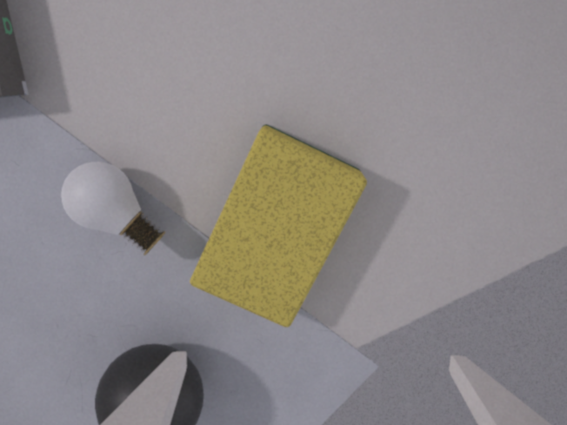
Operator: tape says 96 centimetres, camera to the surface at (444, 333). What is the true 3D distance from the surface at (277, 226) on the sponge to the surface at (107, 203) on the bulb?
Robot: Measured in 3D, the distance from the surface at (277, 226) on the sponge to the surface at (107, 203) on the bulb is 7.9 centimetres.
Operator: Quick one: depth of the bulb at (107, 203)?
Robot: Measured from the camera, the bulb at (107, 203) is 23.7 centimetres away.
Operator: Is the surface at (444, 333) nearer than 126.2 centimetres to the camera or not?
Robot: yes
